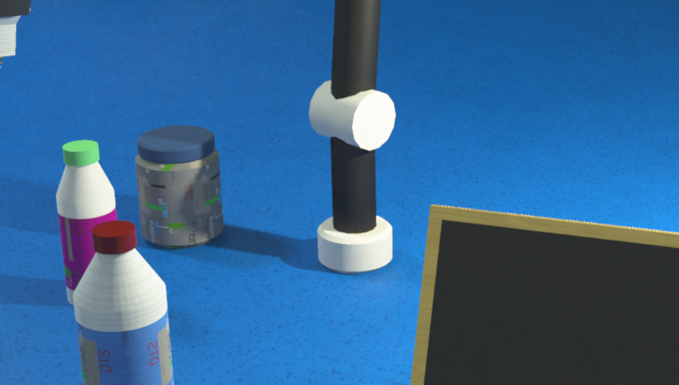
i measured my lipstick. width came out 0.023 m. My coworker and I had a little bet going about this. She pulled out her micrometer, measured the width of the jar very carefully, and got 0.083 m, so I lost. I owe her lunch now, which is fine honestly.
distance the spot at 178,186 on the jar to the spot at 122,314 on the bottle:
0.37 m
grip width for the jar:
0.083 m
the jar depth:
1.306 m
